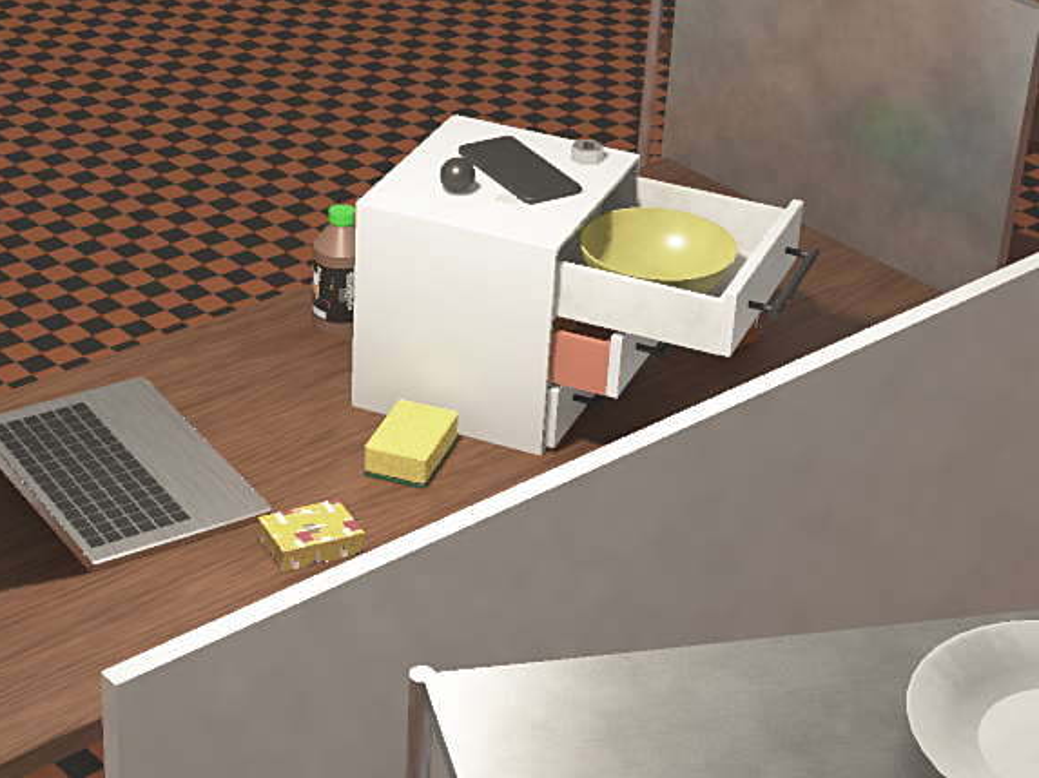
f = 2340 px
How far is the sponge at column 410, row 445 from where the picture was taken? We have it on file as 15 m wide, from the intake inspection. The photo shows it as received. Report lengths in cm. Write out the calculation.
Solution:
15 m can't be right, so I'll go by the picture.
Actual span ≈ 8.8 cm
Opposite edges: (373, 435), (449, 452)
Apparent span = √((449 - 373)² + (452 - 435)²) = 78 px
Depth = focal length × actual span / apparent span = 2340 × 8.8 / 78 = 264.0 cm
